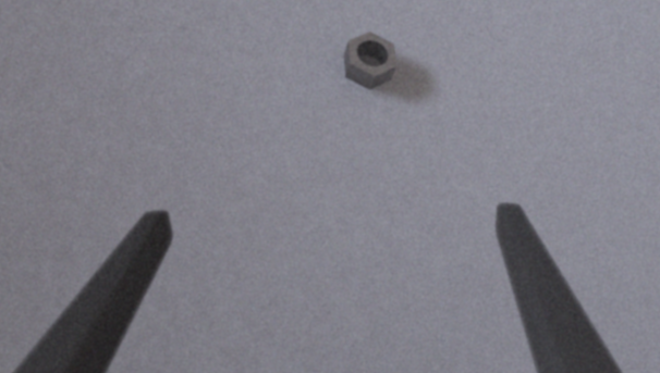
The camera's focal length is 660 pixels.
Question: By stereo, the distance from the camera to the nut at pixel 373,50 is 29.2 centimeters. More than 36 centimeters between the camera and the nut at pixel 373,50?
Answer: no

